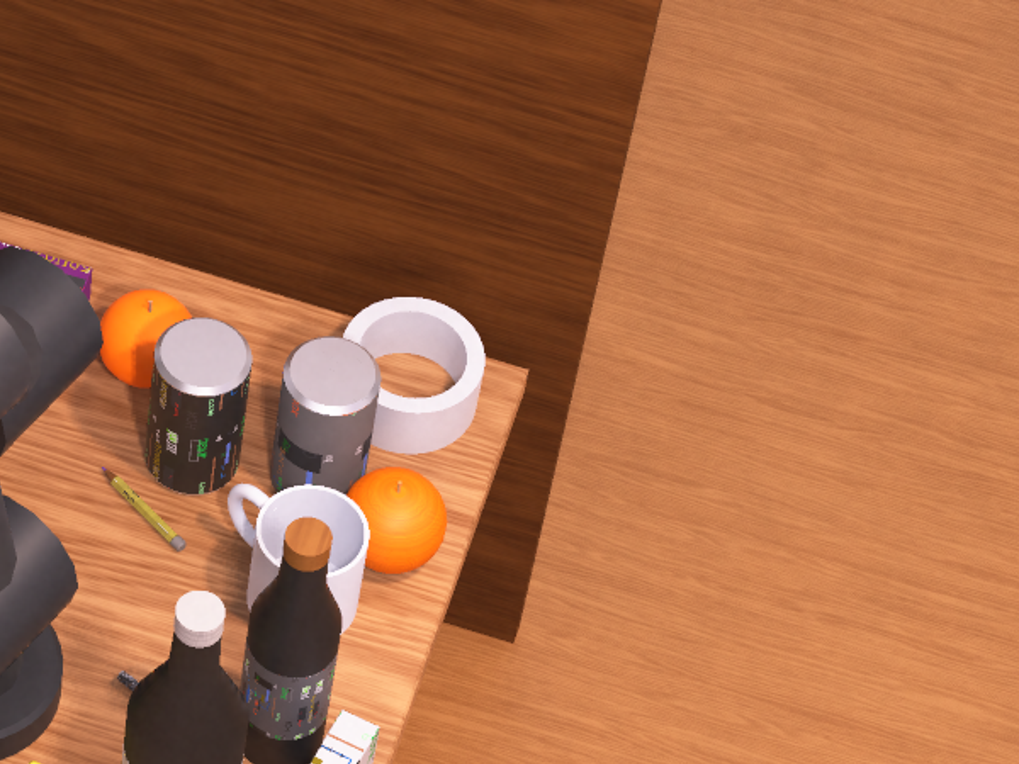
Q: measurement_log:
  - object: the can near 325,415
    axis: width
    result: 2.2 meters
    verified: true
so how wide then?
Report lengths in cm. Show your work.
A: 2.2 meters can't be right, so I'll go by the picture.
Depth: about 303.7 cm
Edges: (279, 411), (372, 423)
Size in the image = sqrt((372 - 279)^2 + (423 - 411)^2) = 94 px
Focal length: about 4510 px
Physical size = depth * size in the image / focal length = 303.7 * 94 / 4510 = 6.3 cm
